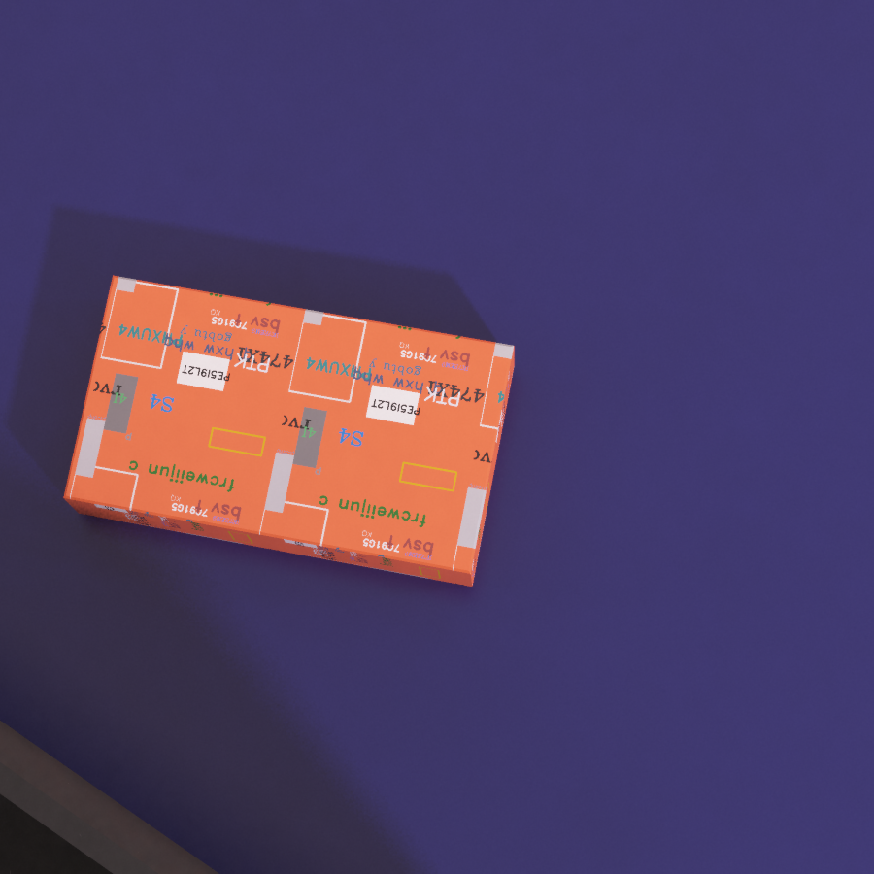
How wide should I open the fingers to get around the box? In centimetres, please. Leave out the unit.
8.3
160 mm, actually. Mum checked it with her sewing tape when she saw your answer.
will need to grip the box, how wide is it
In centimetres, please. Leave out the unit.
16
